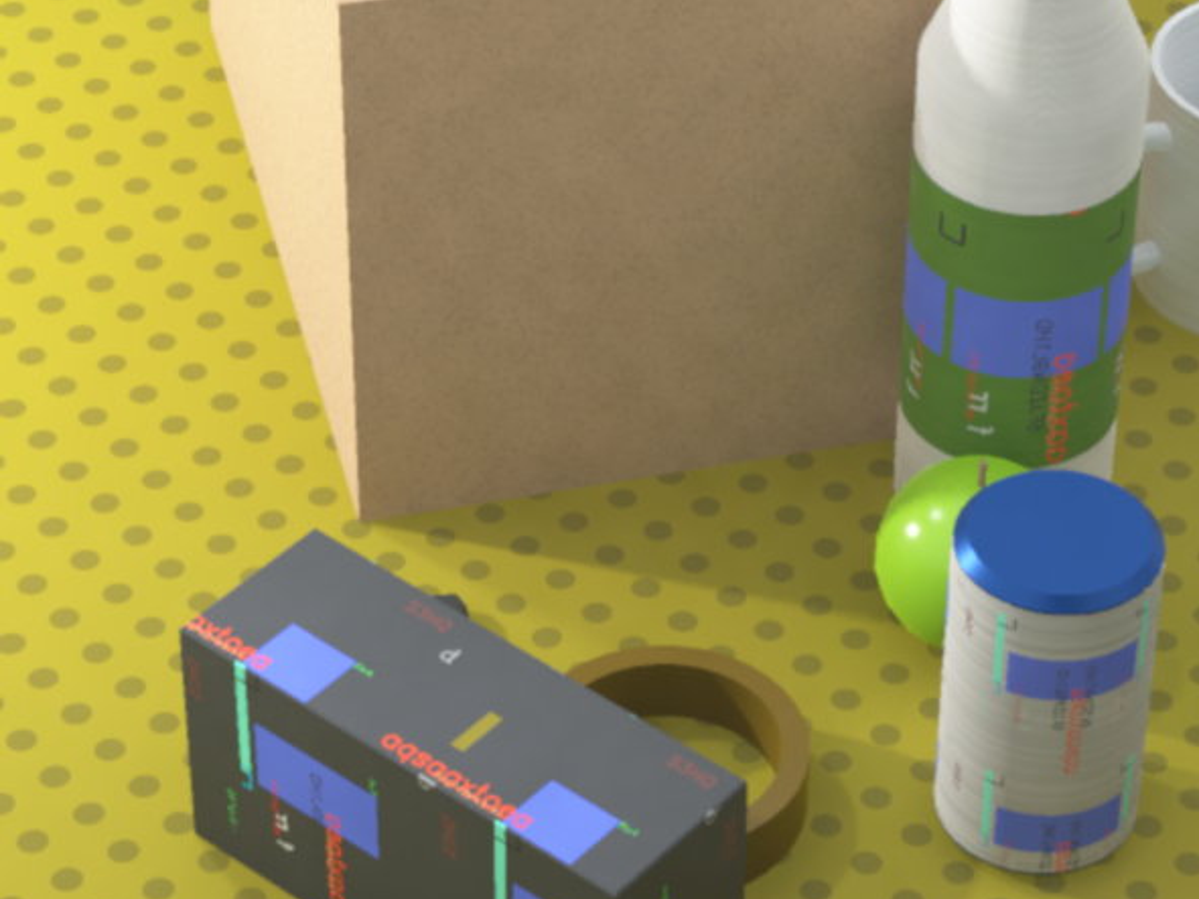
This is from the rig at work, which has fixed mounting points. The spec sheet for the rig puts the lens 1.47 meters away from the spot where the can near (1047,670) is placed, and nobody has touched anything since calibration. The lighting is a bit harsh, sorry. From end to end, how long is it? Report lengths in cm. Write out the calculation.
Depth: about 147.0 cm (from the question)
Edges: (1026, 871), (1066, 471)
Span in the image = sqrt((1066 - 1026)^2 + (871 - 471)^2) = 402 px
Focal length: about 4650 px
Actual span = depth * span in the image / focal length = 147.0 * 402 / 4650 = 12.7 cm
